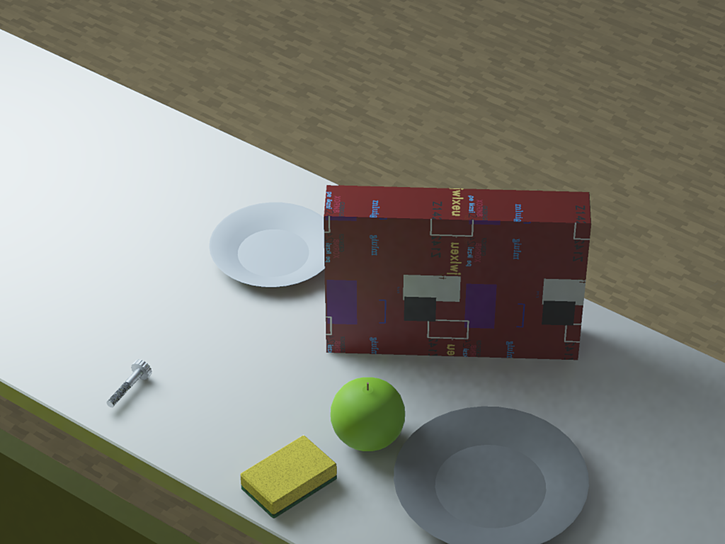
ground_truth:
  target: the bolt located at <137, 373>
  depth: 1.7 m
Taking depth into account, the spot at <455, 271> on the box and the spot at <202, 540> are 0.8 m apart.
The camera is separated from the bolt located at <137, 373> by 1.7 m.
